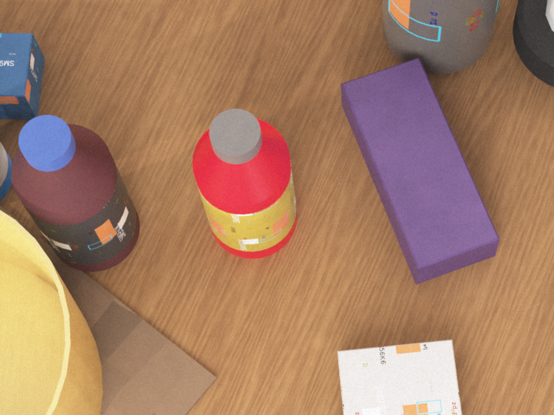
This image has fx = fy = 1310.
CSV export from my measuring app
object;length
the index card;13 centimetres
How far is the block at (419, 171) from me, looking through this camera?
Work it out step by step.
Physical size ≈ 14.6 cm
Opposite edges: (379, 71), (460, 268)
Apparent size = √((460 − 379)² + (268 − 71)²) = 213 px
Depth = focal length × physical size ÷ apparent size = 1310 × 14.6 ÷ 213 = 89.8 cm
